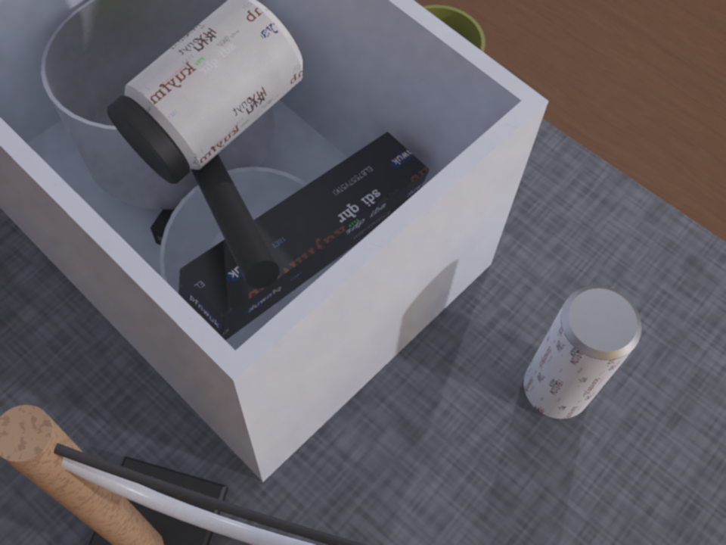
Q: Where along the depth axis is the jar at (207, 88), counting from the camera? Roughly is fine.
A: I'd say 55 centimeters.
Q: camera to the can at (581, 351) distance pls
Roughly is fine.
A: The can at (581, 351) sits about 57 centimeters away.
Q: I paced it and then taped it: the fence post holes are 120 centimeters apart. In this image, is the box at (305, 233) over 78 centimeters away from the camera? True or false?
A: False.
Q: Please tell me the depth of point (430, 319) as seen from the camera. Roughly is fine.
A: About 71 centimeters from the camera.
